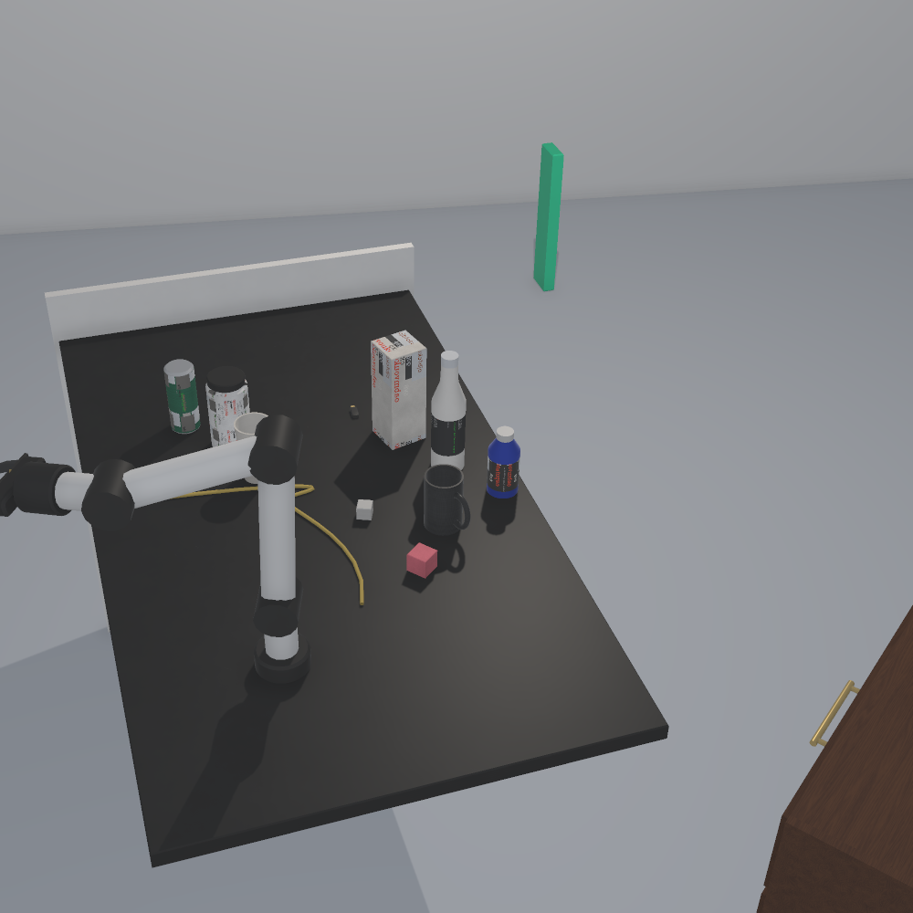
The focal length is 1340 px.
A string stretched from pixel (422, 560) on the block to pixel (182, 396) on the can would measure 0.58 m.
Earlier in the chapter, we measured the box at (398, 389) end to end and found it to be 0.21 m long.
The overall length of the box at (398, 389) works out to 0.21 m.
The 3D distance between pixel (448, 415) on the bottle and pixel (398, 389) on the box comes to 0.12 m.
